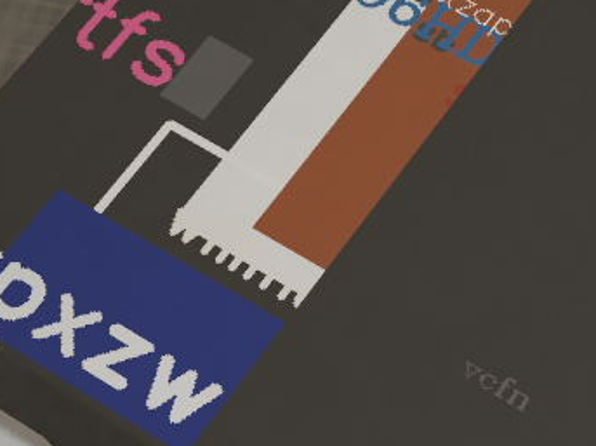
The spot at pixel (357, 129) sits 42.6 centimetres from the camera.
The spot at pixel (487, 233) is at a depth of 41.3 centimetres.
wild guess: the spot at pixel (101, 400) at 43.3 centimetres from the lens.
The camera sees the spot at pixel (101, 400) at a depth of 40 centimetres.
